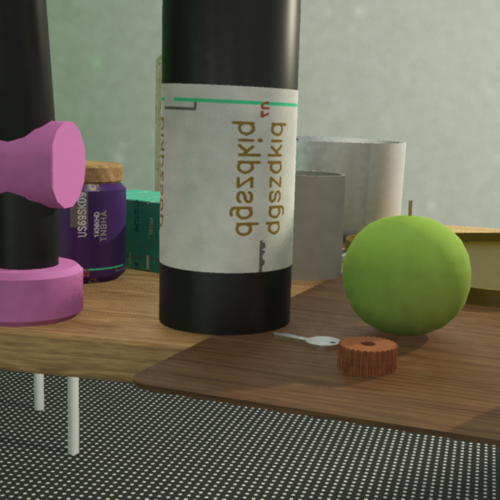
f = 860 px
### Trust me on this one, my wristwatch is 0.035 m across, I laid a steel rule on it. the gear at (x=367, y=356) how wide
About 0.033 m.

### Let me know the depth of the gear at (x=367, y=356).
About 0.467 m.

